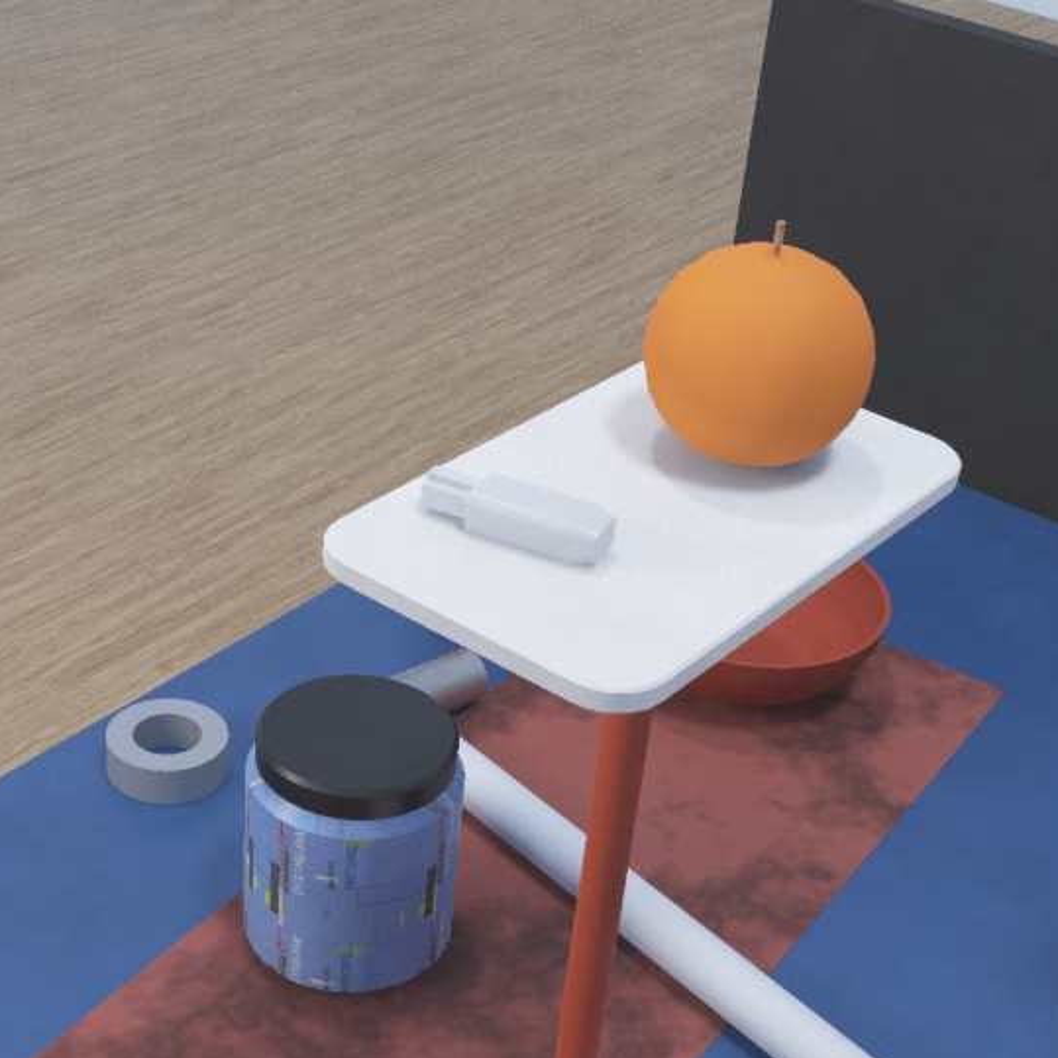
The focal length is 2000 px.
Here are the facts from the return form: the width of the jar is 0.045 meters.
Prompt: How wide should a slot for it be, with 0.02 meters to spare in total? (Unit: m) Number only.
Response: 0.065

